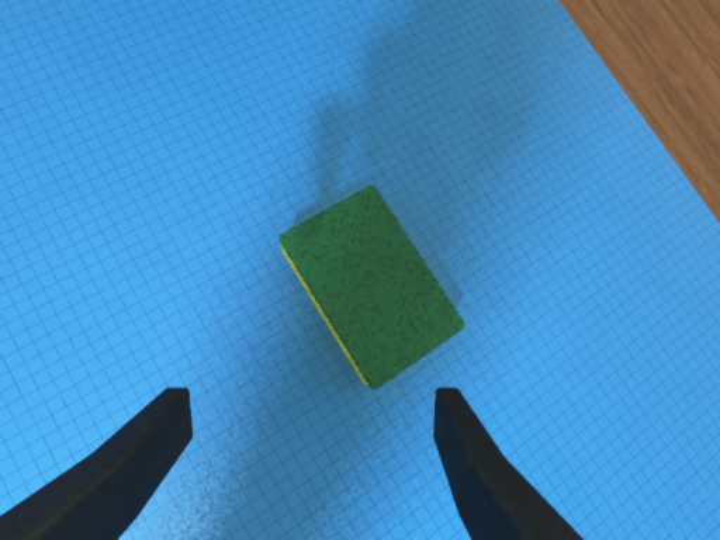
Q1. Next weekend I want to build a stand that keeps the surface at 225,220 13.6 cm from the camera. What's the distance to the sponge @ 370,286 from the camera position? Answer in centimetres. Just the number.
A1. 23.2

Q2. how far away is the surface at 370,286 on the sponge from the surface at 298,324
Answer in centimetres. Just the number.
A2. 5.8

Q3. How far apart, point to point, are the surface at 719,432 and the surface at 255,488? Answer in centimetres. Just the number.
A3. 32.8

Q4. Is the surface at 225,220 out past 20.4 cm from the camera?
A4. yep

